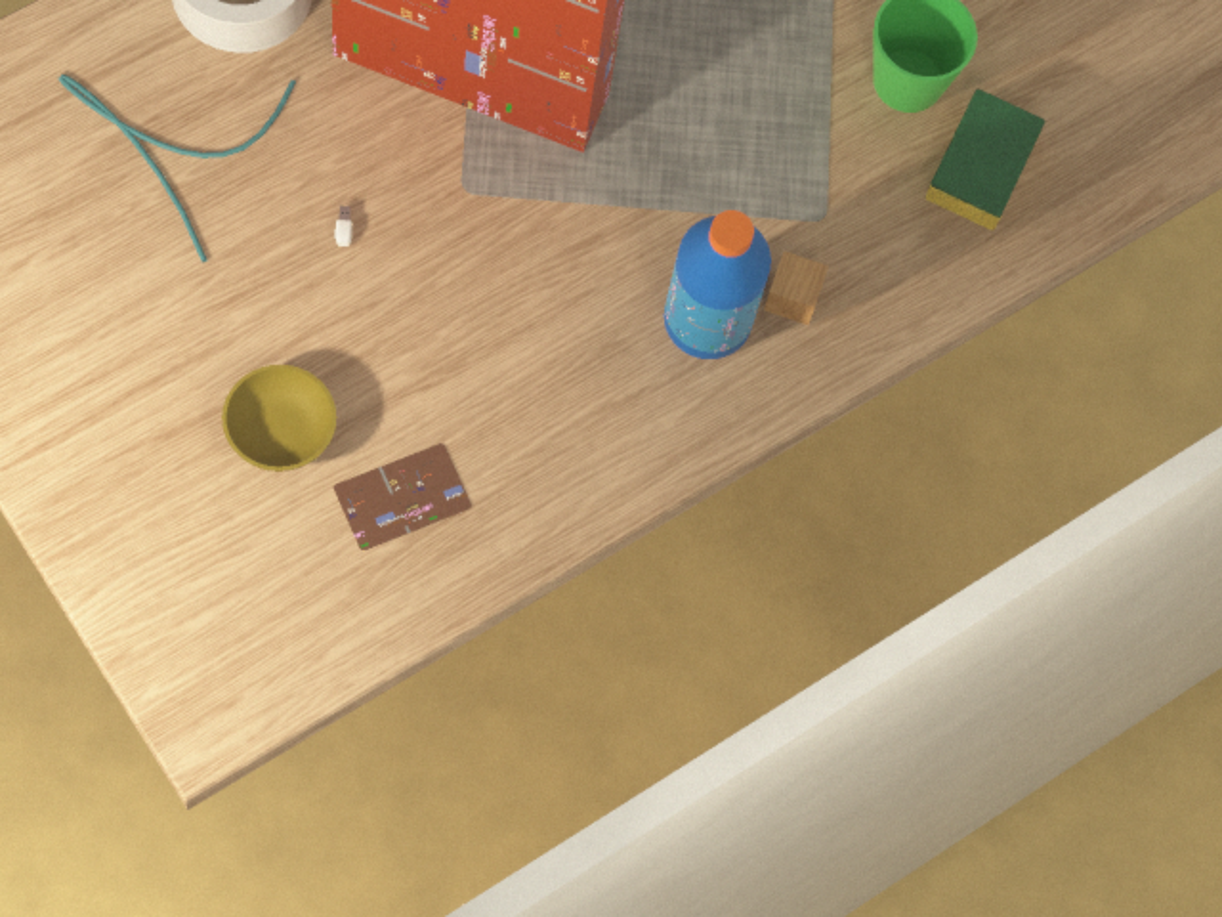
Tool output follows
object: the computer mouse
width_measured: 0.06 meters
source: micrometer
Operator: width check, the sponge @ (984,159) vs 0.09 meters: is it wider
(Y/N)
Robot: N.
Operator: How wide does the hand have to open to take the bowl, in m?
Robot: 0.08 meters.
